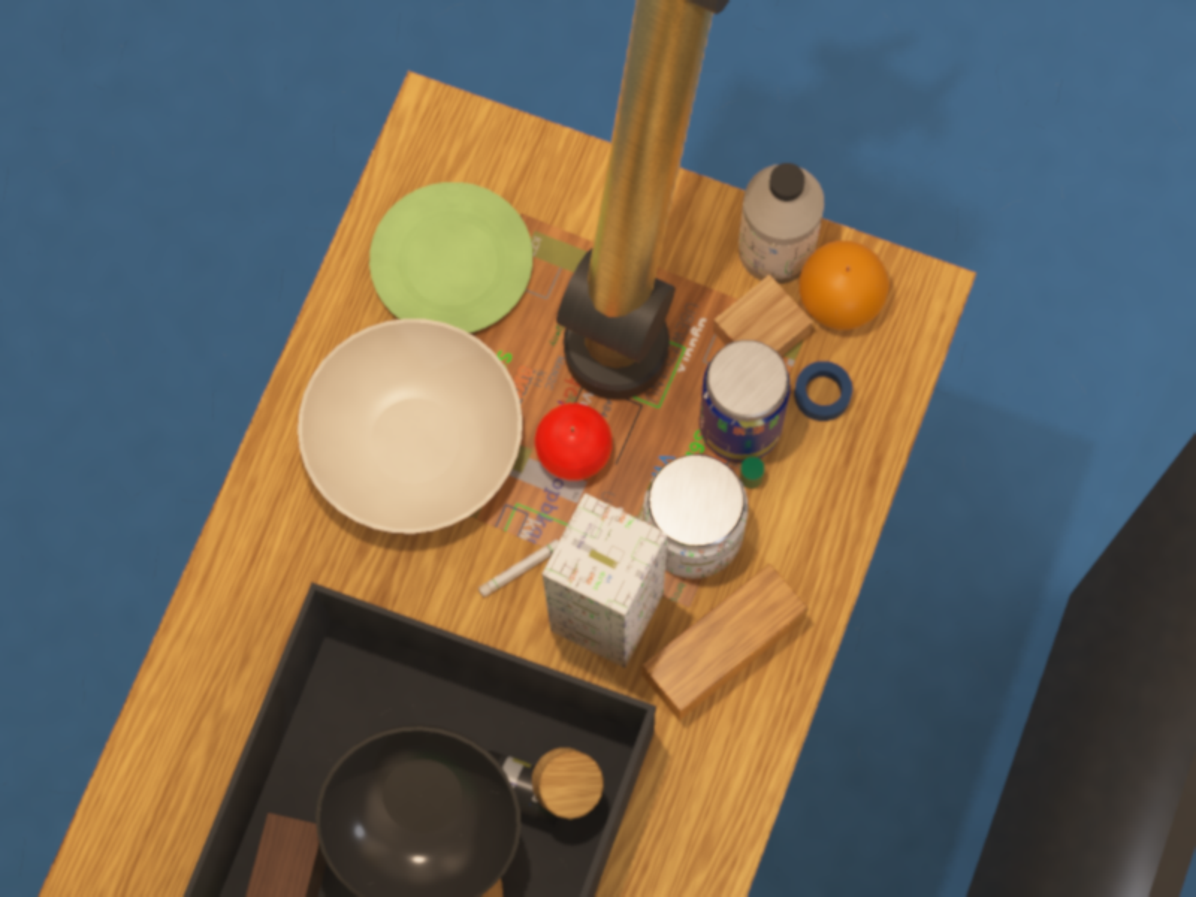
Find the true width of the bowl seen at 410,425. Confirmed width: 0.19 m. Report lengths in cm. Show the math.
Real size ≈ 19.0 cm (your figure)
No estimate is needed, so the answer is 19.0 cm.
